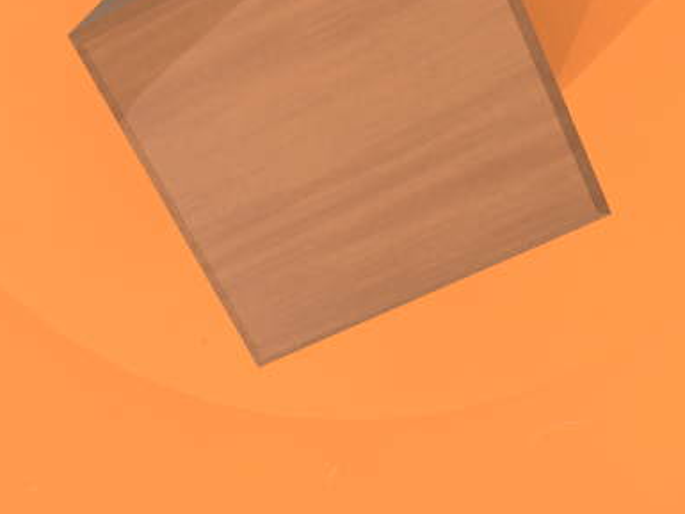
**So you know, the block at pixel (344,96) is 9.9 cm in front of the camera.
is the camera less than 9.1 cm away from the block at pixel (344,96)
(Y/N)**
N

